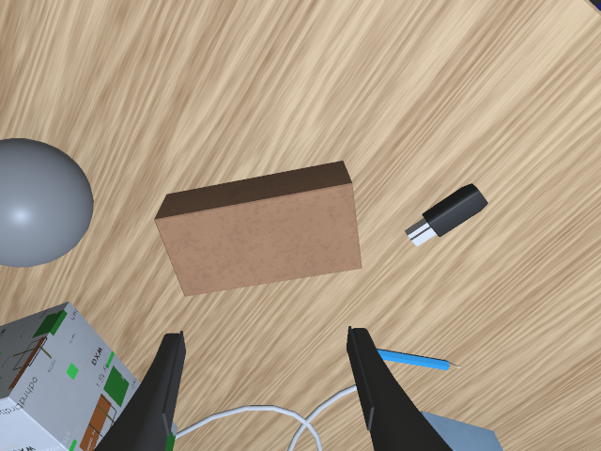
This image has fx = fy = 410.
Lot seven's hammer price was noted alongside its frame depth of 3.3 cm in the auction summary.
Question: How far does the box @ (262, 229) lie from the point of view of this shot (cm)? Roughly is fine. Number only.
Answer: 24

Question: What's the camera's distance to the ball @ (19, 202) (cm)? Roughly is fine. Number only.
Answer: 19

